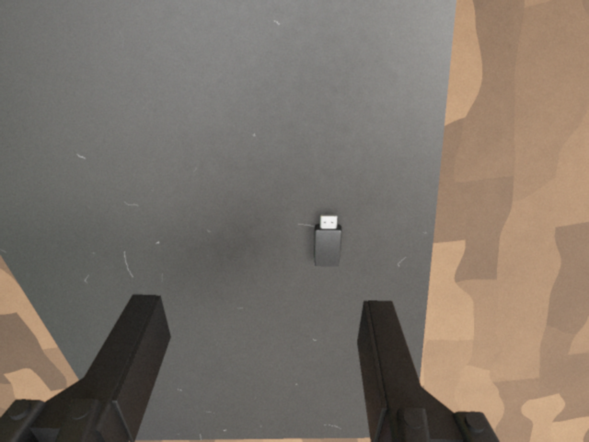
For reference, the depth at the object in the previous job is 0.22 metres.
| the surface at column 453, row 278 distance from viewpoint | 0.214 metres |
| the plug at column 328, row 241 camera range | 0.197 metres |
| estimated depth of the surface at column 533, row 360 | 0.246 metres |
